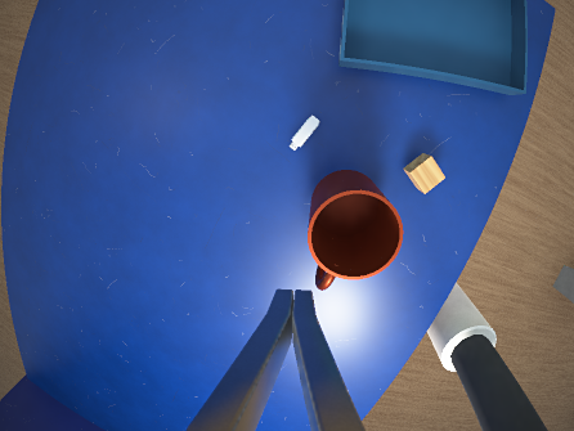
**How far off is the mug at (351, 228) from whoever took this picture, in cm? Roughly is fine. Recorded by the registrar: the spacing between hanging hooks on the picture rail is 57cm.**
36cm.

